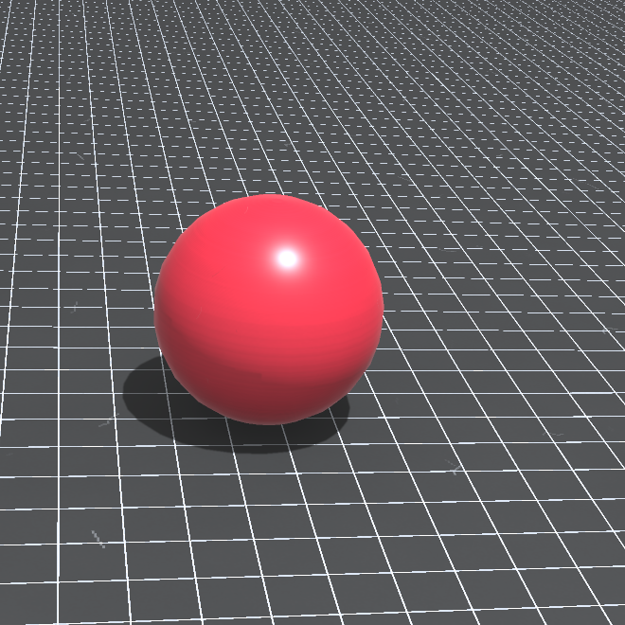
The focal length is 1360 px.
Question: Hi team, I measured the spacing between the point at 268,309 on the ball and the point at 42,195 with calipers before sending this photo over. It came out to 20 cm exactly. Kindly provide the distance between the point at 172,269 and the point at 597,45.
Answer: It comes to 55.9 cm.

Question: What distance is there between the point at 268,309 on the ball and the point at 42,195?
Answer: It comes to 20 cm.

